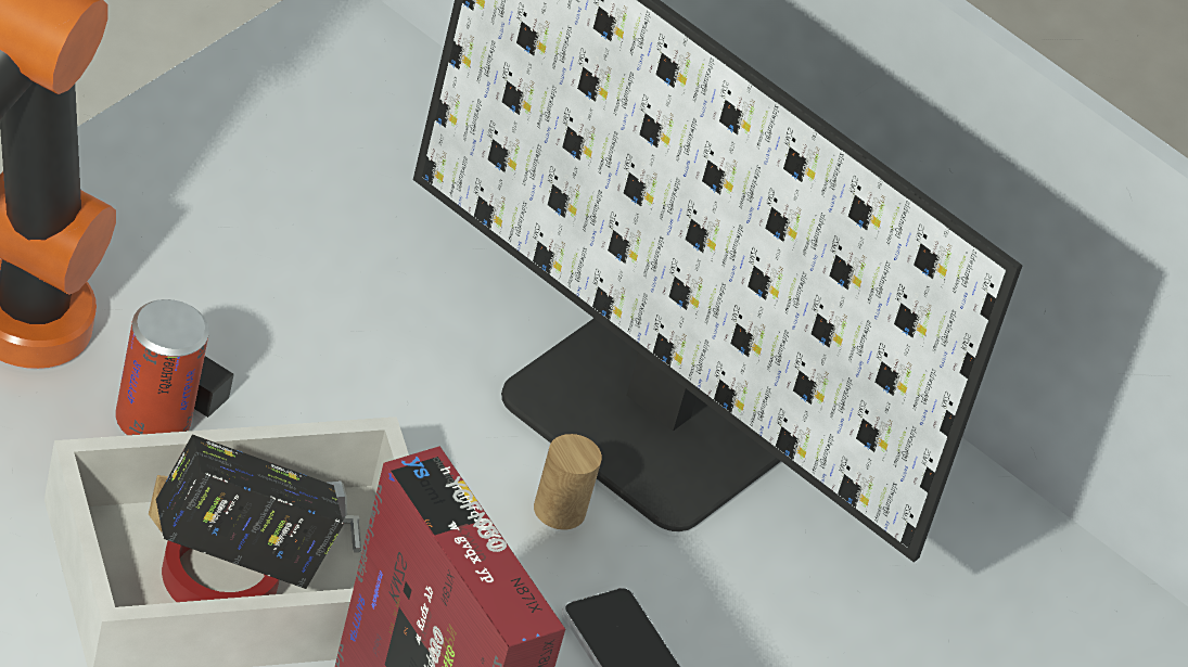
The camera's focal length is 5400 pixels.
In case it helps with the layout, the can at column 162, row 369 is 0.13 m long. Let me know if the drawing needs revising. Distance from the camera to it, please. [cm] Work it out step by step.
Real size = 13.0 cm (your figure)
Edge pixels: (151, 433), (175, 300)
Size in the image = √((175 − 151)² + (433 − 300)²) = 135 px
Distance = focal length × real size / size in the image = 5400 × 13.0 / 135 = 520.0 cm
